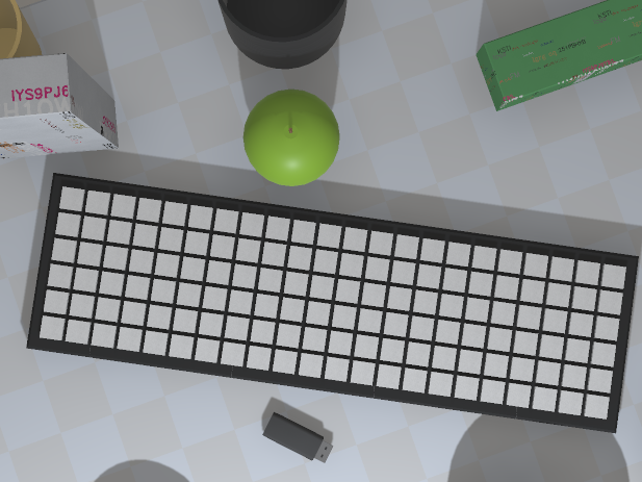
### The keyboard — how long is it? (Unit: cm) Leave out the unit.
43.2

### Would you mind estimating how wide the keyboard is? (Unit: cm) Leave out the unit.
12.9

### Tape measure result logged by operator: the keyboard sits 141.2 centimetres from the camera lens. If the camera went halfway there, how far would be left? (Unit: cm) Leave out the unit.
70.6

